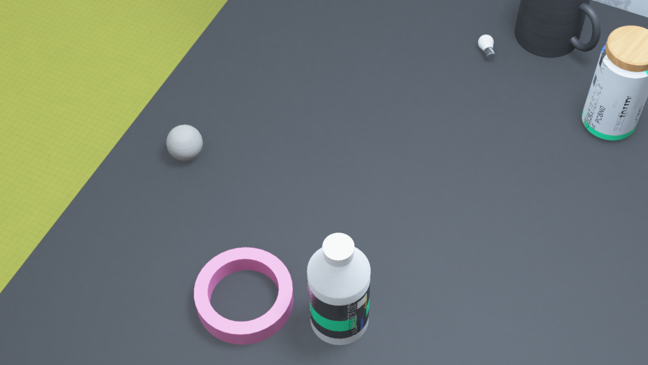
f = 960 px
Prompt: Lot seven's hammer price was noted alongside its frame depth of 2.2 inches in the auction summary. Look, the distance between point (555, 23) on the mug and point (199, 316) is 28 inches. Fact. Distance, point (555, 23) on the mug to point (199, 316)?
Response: A string stretched from point (555, 23) on the mug to point (199, 316) would measure 28 inches.

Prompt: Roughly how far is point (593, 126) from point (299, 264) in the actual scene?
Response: Taking depth into account, point (593, 126) and point (299, 264) are 19.4 inches apart.

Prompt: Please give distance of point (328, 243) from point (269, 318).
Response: Point (328, 243) and point (269, 318) are 6.9 inches apart.

